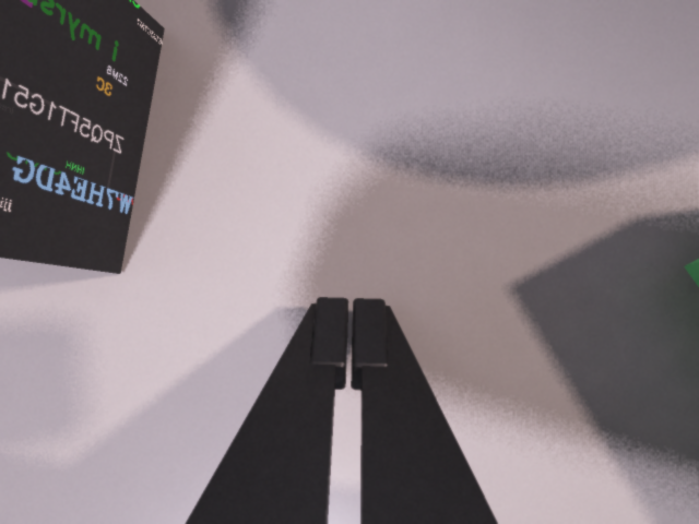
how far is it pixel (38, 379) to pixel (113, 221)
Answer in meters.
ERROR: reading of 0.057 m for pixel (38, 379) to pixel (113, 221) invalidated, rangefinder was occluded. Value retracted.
The direct distance between pixel (38, 379) and pixel (113, 221) works out to 0.051 m.

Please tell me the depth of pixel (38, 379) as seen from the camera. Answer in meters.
The range from the camera to pixel (38, 379) is 0.137 m.

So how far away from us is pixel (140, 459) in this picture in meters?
Seen from the camera, pixel (140, 459) lies at a depth of 0.126 m.

